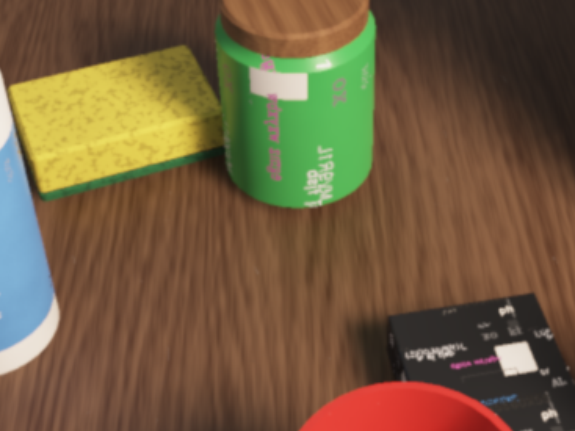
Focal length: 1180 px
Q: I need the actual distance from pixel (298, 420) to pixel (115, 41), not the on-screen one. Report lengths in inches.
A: Close to 12.8 inches.
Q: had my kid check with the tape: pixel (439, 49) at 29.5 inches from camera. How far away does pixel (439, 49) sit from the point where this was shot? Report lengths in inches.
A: 29.5 inches, going by the figure you gave.
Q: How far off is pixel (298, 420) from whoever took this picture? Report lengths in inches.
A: 21.4 inches.
